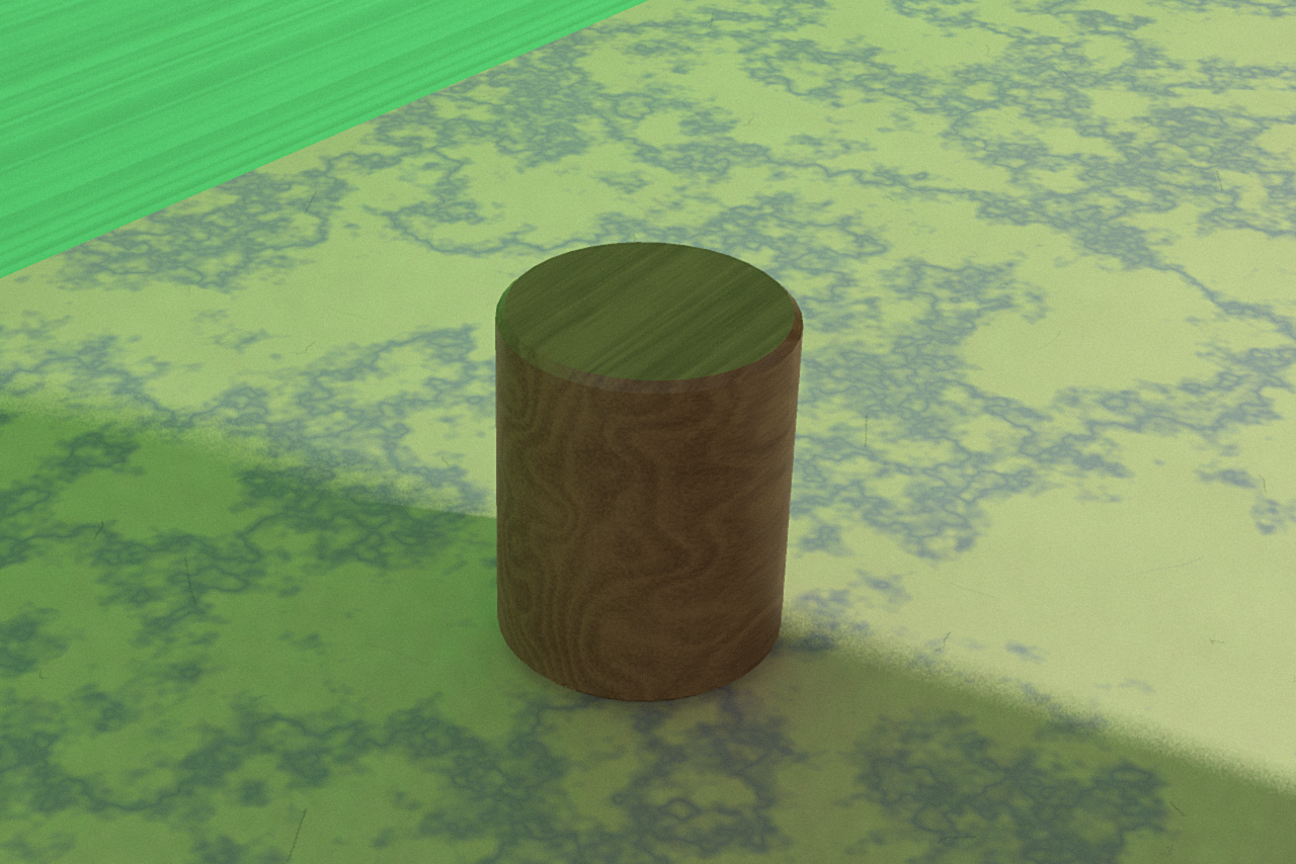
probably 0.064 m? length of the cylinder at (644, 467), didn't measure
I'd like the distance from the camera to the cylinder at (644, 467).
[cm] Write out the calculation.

Physical span ≈ 7.4 cm
Endpoints: (649, 242), (649, 701)
Span in pixels = 701 - 242 = 459 px
Focal length ≈ 2280 px
Depth = focal length × physical span / span in pixels = 2280 × 7.4 / 459 = 36.8 cm
